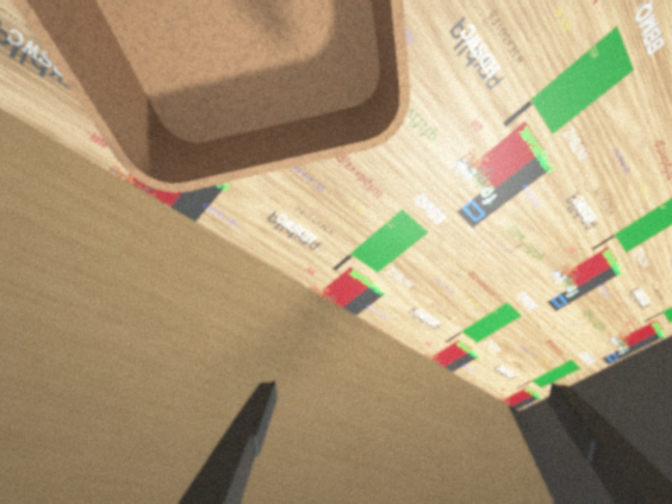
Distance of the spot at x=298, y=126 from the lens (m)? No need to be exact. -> 0.22 m
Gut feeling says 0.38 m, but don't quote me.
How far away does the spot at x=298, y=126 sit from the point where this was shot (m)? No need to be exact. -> 0.22 m
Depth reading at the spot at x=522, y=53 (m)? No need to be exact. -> 0.21 m
